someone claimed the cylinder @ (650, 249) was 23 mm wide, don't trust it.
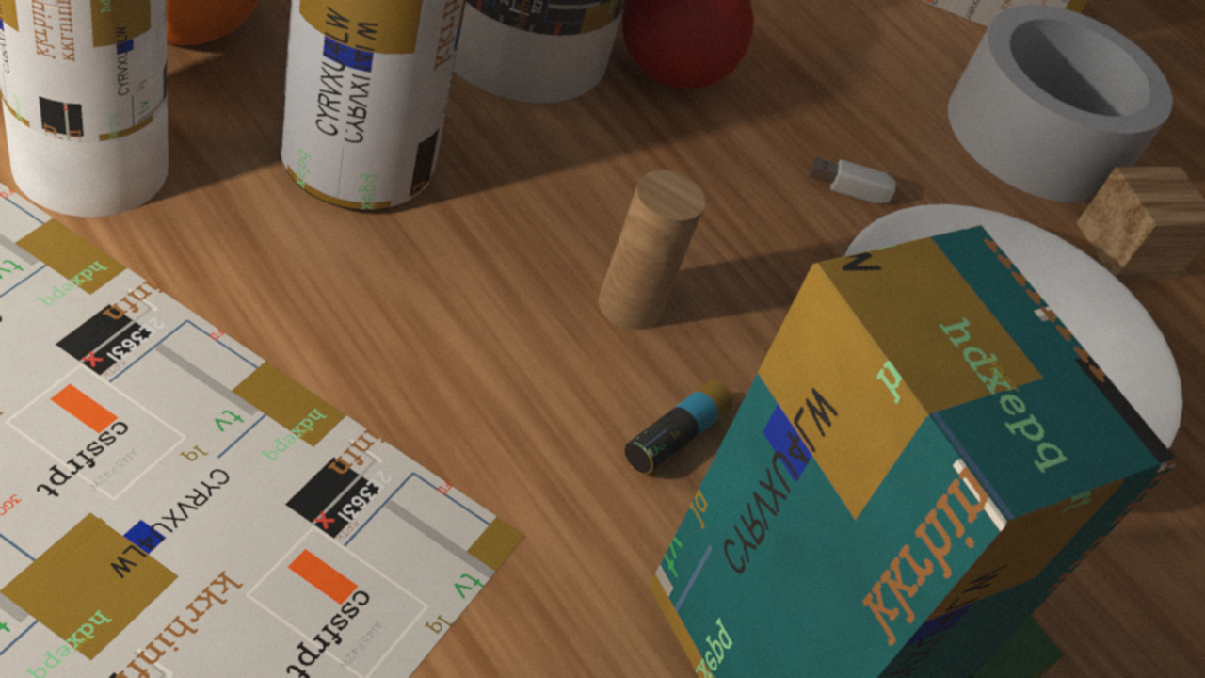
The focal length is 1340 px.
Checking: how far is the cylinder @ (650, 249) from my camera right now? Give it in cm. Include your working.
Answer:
Real size ≈ 2.6 cm
Edge pixels: (619, 239), (682, 261)
Apparent size = sqrt((682 - 619)^2 + (261 - 239)^2) = 67 px
Depth = focal length * real size / apparent size = 1340 * 2.6 / 67 = 52.0 cm
